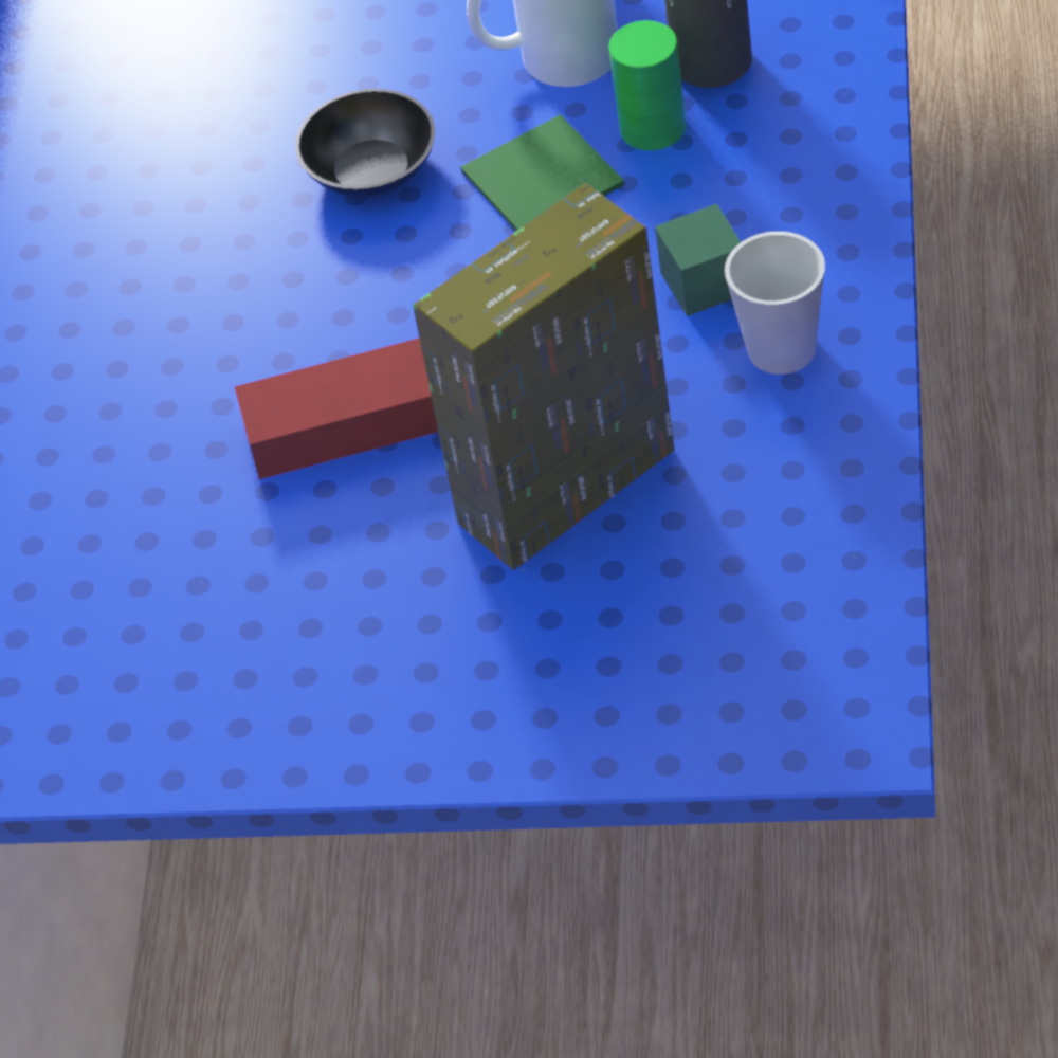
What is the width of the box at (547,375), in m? Width-wise, the box at (547,375) comes in at 0.16m.
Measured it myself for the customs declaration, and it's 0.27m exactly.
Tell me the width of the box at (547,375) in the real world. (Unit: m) The true width of the box at (547,375) is 0.27m.
